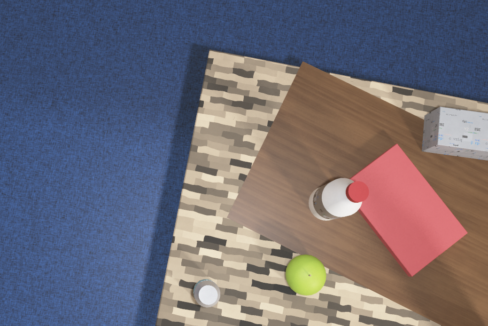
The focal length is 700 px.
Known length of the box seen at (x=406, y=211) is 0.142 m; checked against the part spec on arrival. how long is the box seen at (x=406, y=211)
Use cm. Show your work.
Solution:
True size = 14.2 cm, as given
No estimate is needed, so the answer is 14.2 cm.
